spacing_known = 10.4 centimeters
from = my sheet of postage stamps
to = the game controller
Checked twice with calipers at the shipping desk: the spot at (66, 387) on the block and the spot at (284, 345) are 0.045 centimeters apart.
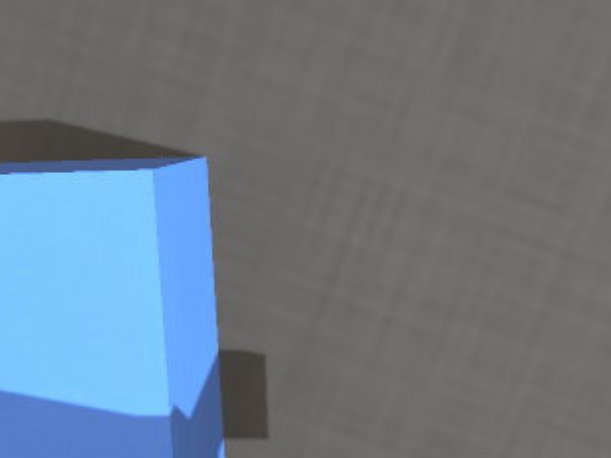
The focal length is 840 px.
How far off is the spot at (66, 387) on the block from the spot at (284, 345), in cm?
It looks closer to 4 centimeters, so I'd double-check that 0.045 centimeters.

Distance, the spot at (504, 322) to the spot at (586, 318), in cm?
approx. 1.3 centimeters

